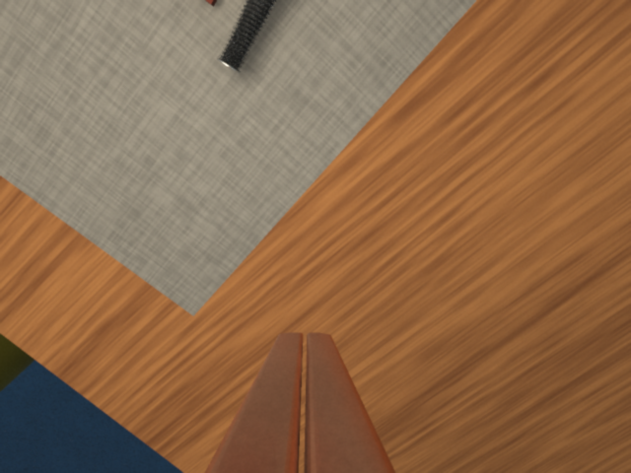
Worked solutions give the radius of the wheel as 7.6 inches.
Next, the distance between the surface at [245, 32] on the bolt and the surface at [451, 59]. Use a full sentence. Measured in 3D, the distance from the surface at [245, 32] on the bolt to the surface at [451, 59] is 5 inches.
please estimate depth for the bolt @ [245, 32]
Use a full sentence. Along the camera's viewing axis, the bolt @ [245, 32] is 9 inches out.
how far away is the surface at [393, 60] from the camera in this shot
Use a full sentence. The distance between the lens and the surface at [393, 60] is 10 inches.
